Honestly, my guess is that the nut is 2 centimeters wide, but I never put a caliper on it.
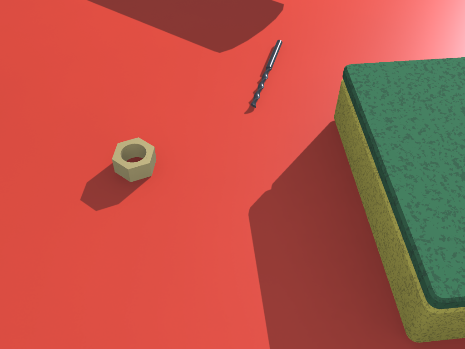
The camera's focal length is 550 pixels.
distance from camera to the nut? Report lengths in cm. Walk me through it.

Real span: about 1.8 cm
Endpoints: (113, 165), (155, 153)
Span in the image = sqrt((155 - 113)^2 + (165 - 153)^2) = 44 px
Depth = focal length * real span / span in the image = 550 * 1.8 / 44 = 22.5 cm
